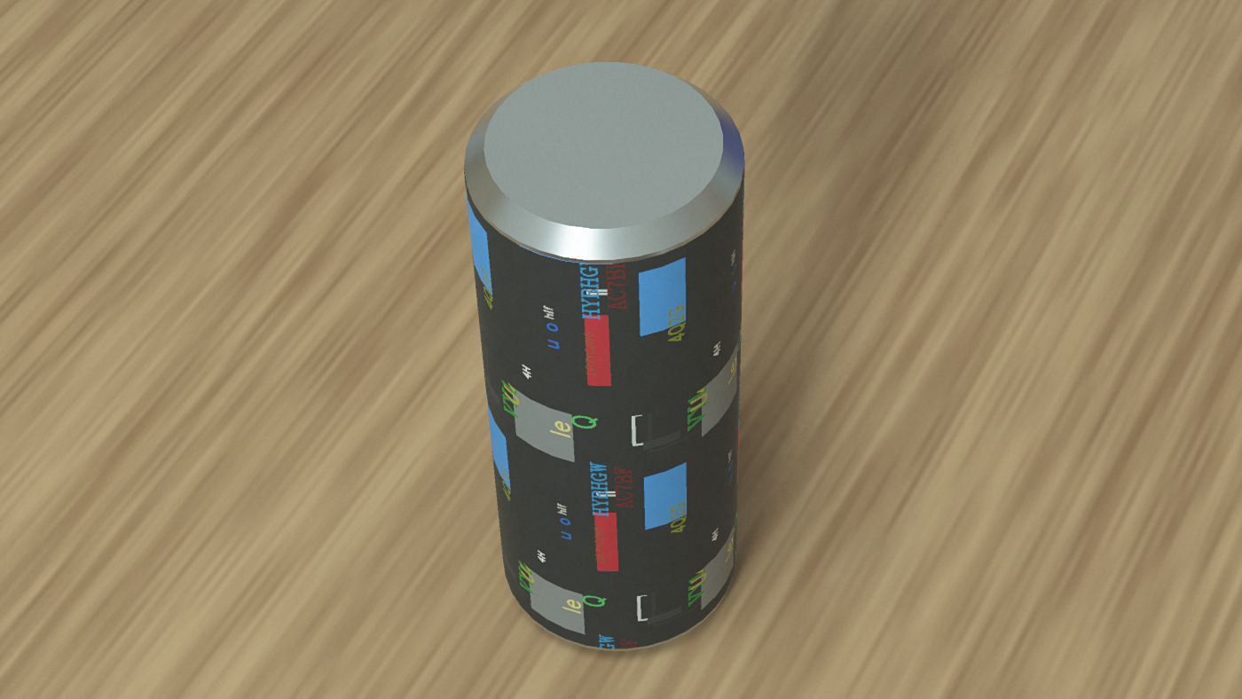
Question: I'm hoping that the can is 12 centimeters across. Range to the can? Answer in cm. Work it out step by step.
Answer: True span ≈ 5.1 cm
Opposite edges: (483, 356), (740, 356)
Apparent span = 740 − 483 = 257 px
Focal length ≈ 2440 px
Distance from the camera = focal length × true span ÷ apparent span = 2440 × 5.1 ÷ 257 = 48.4 cm
